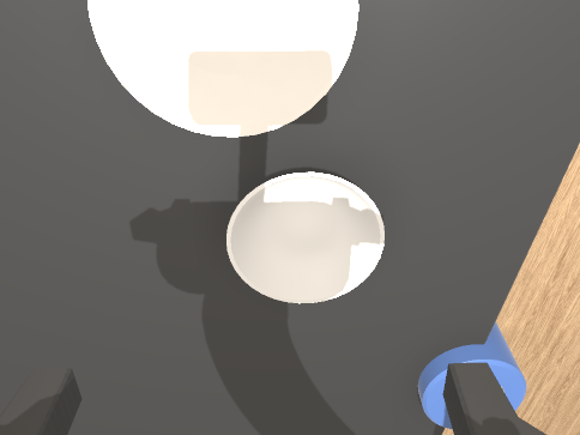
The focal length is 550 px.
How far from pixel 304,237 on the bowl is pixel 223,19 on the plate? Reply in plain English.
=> That's roughly 6.3 in.
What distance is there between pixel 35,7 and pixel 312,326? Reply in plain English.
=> The distance is about 11.8 in.
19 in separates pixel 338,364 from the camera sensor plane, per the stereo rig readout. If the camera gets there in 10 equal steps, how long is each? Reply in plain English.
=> It works out to 1.9 in.
